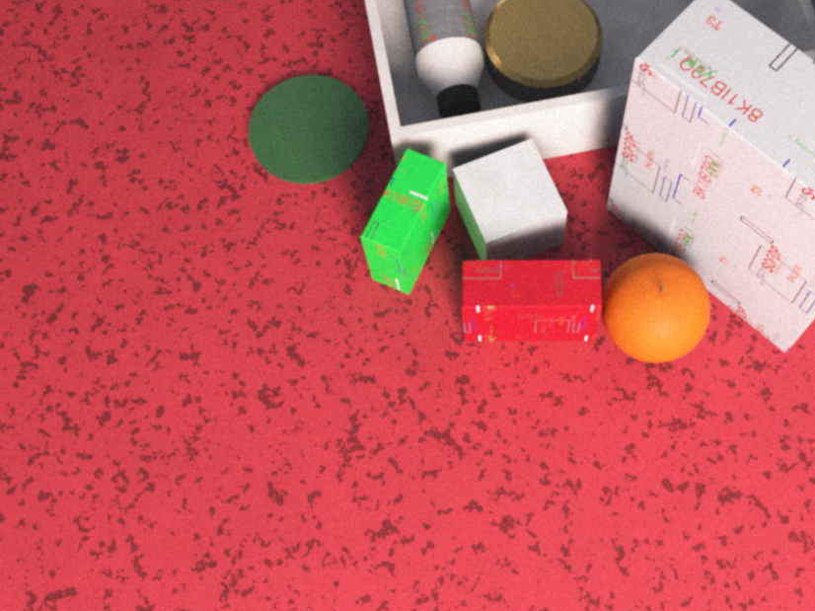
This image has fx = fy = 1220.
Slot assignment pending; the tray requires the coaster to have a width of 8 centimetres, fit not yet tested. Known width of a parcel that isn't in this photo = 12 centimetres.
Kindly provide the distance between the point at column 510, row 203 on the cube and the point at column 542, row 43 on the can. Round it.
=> approximately 14 centimetres
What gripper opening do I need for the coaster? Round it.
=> approximately 9 centimetres
